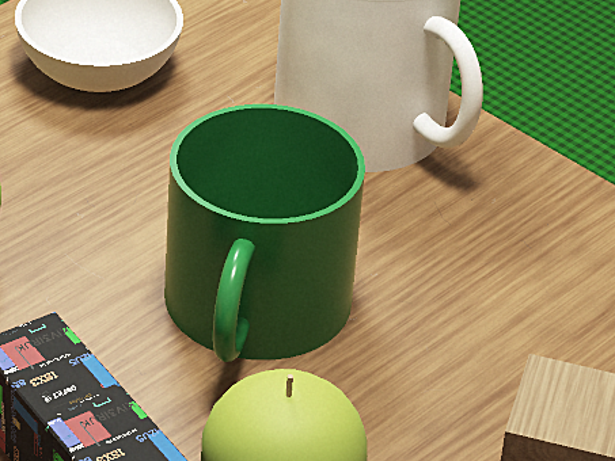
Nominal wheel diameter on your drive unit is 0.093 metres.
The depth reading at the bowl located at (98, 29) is 1.276 metres.
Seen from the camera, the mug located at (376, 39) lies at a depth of 1.157 metres.
